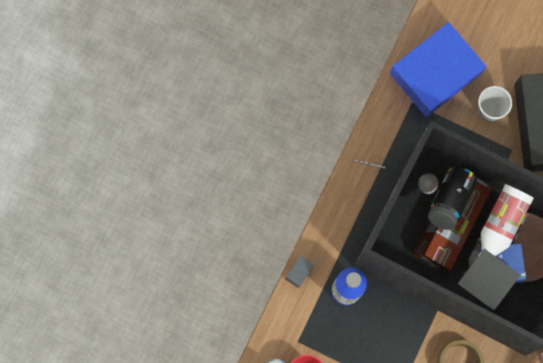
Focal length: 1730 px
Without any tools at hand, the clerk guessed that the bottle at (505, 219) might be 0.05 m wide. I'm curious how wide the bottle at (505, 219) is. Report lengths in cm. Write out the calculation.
Distance from the camera ~ 346.2 cm
Opposite edges: (489, 215), (516, 228)
Span in pixels = sqrt((516 - 489)**2 + (228 - 215)**2) = 30 px
Physical span = distance from the camera * span in pixels / focal length = 346.2 * 30 / 1730 = 6.0 cm
